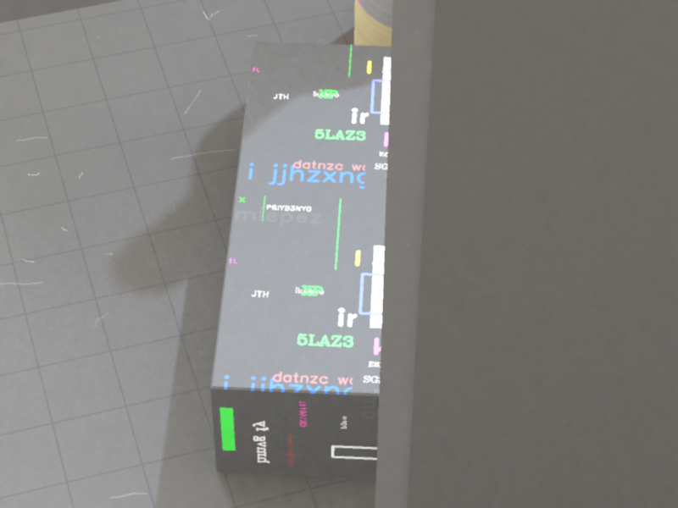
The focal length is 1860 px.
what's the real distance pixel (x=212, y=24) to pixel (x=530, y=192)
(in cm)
60.9 cm.
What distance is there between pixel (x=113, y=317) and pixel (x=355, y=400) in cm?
15.6 cm.
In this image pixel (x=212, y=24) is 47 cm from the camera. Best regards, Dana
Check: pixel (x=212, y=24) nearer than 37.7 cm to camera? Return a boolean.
False
